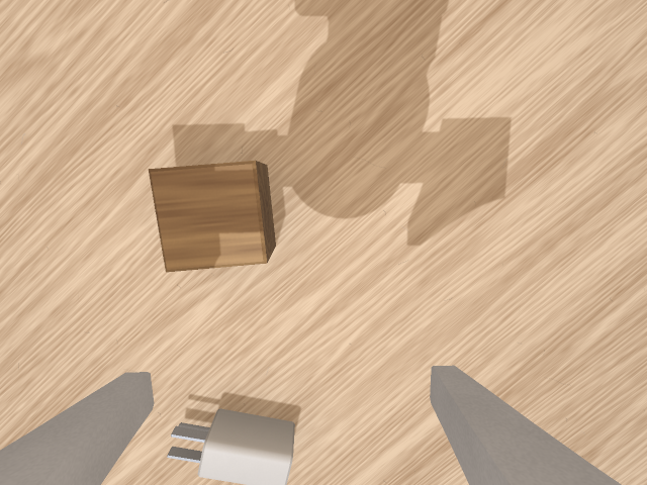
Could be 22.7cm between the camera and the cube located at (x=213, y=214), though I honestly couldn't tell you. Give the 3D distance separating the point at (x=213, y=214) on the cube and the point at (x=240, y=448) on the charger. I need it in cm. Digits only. 12.3
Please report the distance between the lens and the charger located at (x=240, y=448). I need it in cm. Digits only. 17.7
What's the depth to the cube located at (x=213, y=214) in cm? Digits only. 14.1
